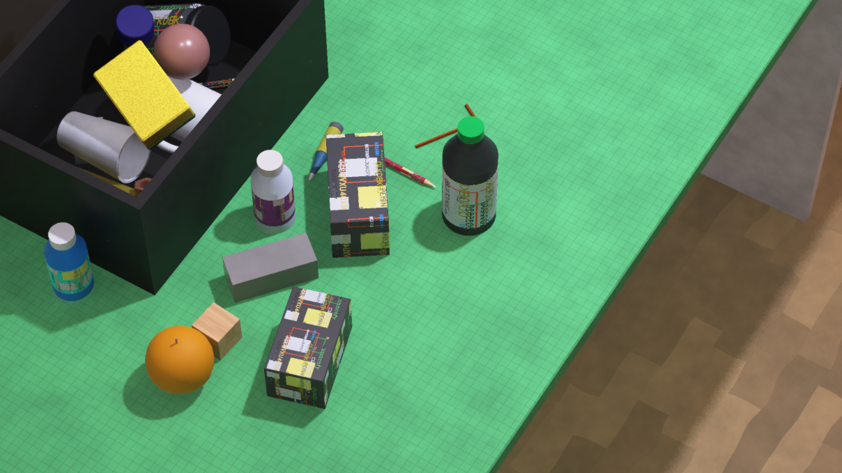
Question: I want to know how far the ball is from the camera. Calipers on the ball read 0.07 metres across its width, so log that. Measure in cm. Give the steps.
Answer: True span = 7.0 cm (as stated)
Edge pixels: (161, 66), (203, 35)
Apparent span = sqrt((203 - 161)^2 + (66 - 35)^2) = 52 px
Focal length ≈ 2220 px
Distance from the camera = focal length * true span / apparent span = 2220 * 7.0 / 52 = 298.8 cm
